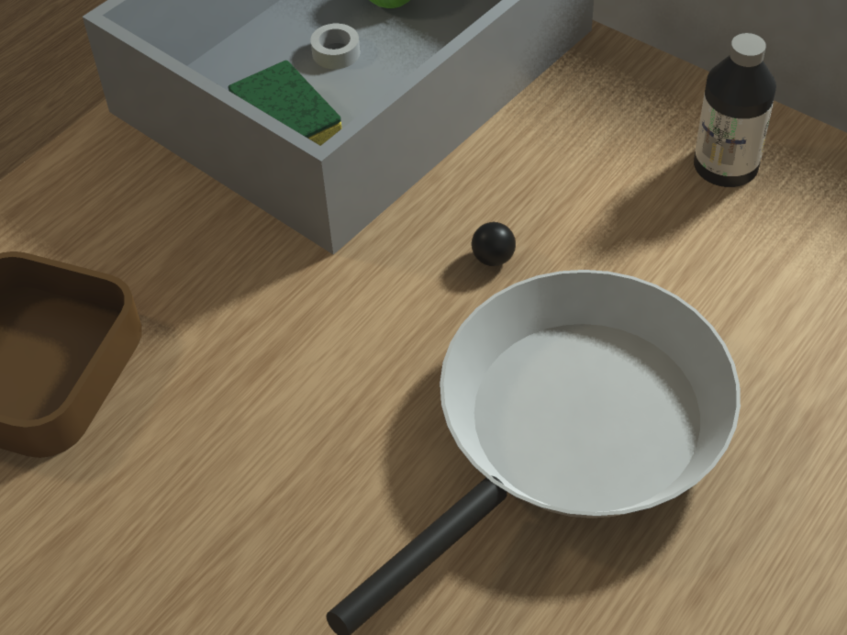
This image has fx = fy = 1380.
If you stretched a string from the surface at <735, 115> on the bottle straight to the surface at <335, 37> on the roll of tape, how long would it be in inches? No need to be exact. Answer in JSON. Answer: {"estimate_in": 17}
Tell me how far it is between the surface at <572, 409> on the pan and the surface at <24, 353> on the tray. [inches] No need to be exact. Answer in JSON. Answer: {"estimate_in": 18}
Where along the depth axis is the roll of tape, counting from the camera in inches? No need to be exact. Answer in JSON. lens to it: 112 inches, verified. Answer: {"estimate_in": 112}
